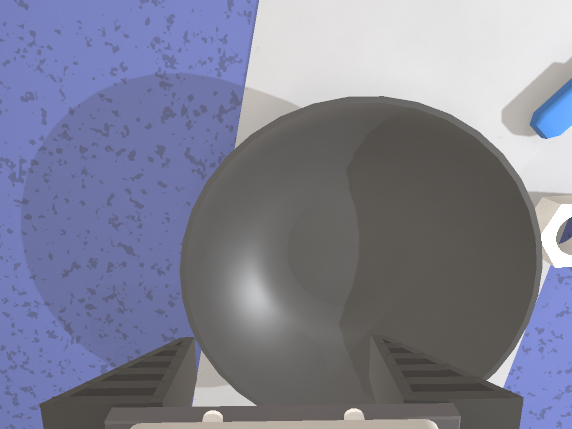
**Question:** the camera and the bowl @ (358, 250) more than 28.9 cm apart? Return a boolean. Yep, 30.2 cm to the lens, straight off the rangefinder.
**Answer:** True

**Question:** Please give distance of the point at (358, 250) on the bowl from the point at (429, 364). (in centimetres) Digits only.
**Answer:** 16.3

